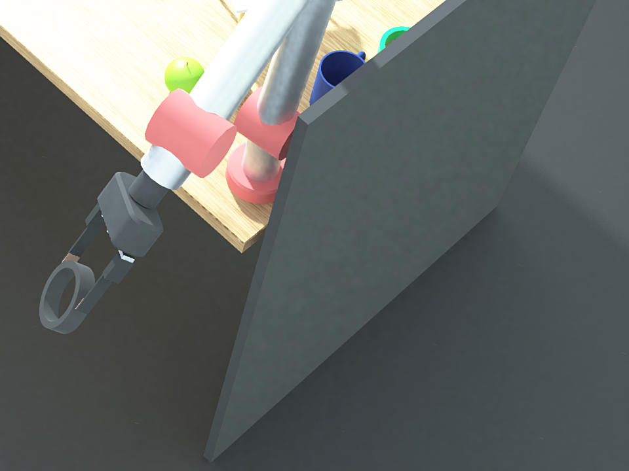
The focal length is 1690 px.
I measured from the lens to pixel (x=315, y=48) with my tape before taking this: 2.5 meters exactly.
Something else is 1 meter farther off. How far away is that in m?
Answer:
That comes to 3.5 meters.
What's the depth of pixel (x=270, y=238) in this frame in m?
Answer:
2.63 meters.
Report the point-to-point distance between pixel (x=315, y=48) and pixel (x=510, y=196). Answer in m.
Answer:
It comes to 1.37 meters.
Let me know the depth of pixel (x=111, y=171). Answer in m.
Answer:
The camera is 3.64 meters from pixel (x=111, y=171).
